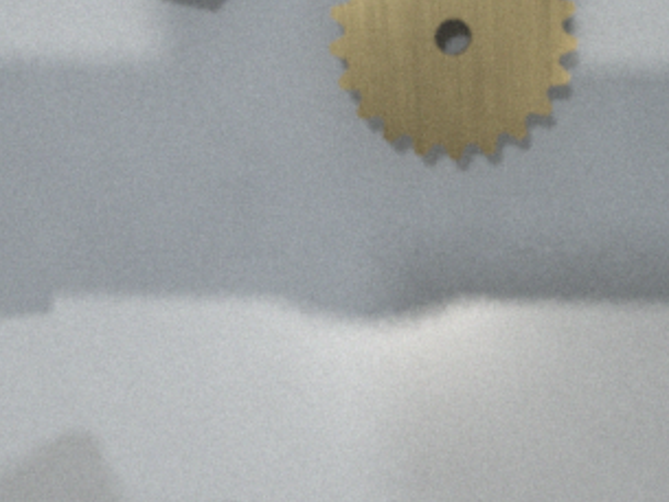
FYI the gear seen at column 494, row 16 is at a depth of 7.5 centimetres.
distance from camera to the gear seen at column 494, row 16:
7.5 centimetres.
